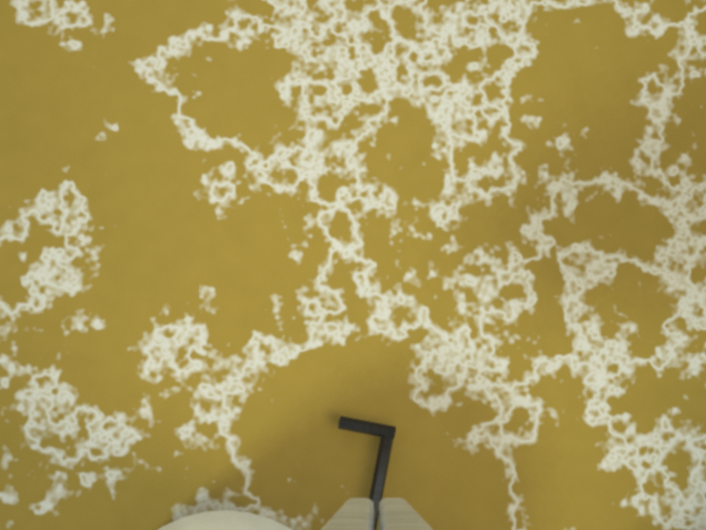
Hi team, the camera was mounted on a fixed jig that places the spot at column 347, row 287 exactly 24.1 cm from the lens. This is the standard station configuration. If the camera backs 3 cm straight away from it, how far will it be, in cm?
That comes to 27.1 cm.

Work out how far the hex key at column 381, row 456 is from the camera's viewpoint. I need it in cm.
Depth: 23.4 cm.

